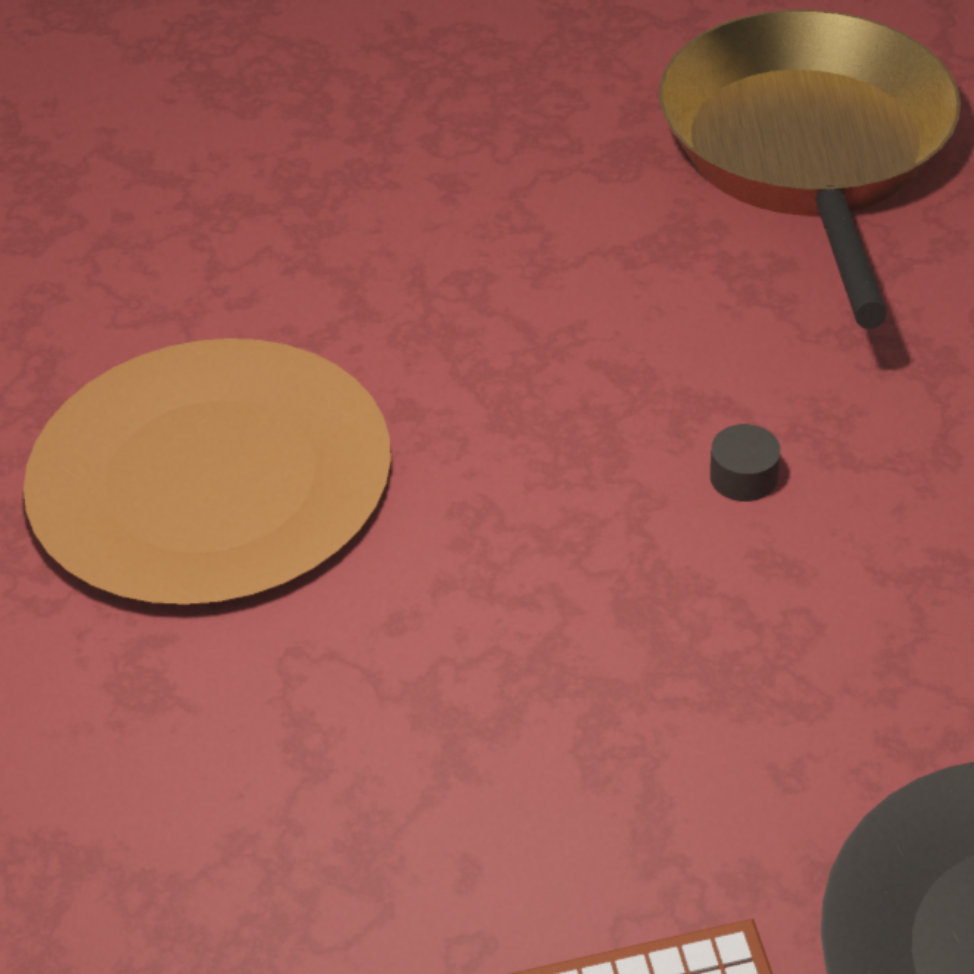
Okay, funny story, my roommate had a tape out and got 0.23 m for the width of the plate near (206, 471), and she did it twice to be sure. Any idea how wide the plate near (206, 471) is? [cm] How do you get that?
True size = 23.0 cm, as given
So the width is 23.0 cm.
